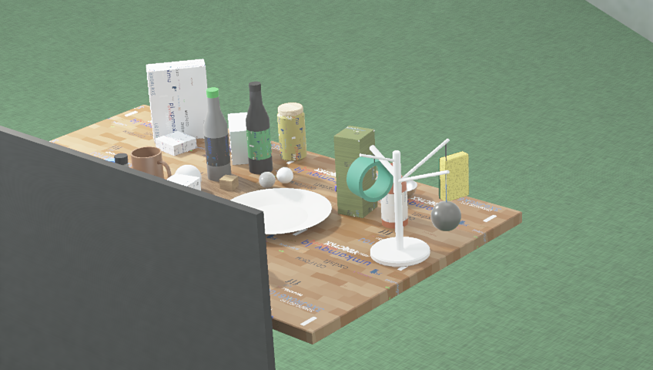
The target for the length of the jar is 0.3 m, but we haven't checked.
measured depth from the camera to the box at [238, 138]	3.94 m
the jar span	0.15 m
